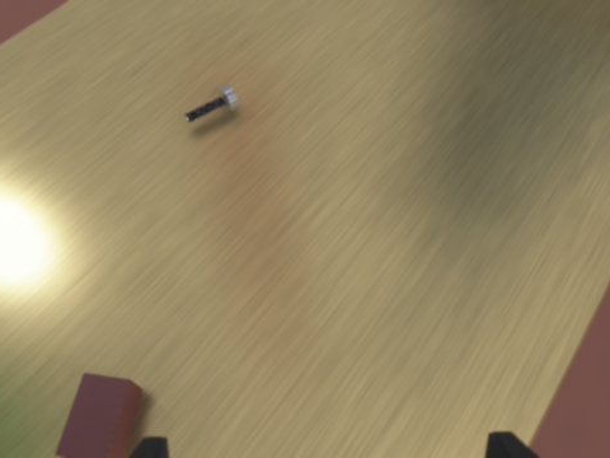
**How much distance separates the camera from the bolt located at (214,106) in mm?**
Looks like 360 millimeters.

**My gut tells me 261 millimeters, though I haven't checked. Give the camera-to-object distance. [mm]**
The depth is 360 millimeters.

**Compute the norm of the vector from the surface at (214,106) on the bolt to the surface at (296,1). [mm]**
My estimate is 159 millimeters.

